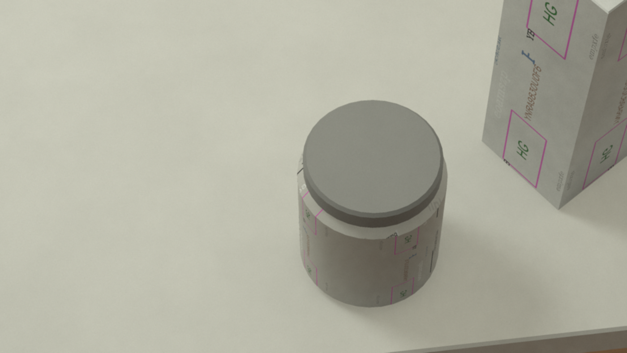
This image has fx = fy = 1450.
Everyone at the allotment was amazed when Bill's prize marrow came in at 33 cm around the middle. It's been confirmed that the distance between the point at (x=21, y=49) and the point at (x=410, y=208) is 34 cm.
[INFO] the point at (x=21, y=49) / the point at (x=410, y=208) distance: 34 cm.
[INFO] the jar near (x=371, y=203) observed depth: 80.2 cm.
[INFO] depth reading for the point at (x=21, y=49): 99.9 cm.
